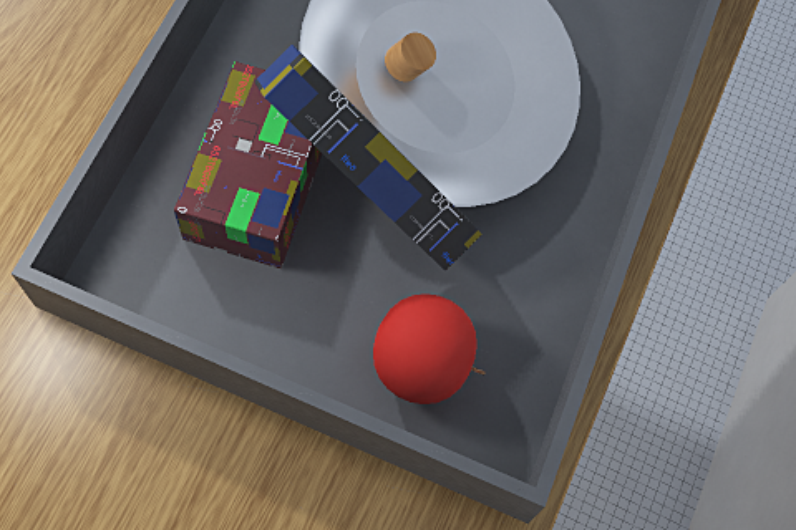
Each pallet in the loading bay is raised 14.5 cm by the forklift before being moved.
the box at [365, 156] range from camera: 81.4 cm
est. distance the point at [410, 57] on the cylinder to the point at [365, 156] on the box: 12.9 cm
